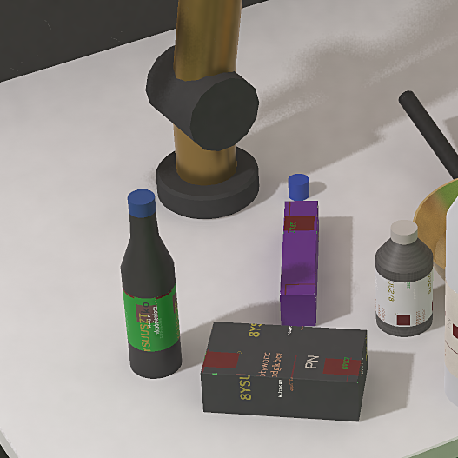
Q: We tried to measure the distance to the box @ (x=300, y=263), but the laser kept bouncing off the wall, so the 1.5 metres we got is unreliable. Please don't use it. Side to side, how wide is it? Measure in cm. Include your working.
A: Distance from the camera ≈ 260.8 cm
Edges: (281, 262), (317, 263)
Size in pixels = sqrt((317 - 281)^2 + (263 - 262)^2) = 36 px
Focal length ≈ 2220 px
Actual size = distance from the camera * size in pixels / focal length = 260.8 * 36 / 2220 = 4.2 cm
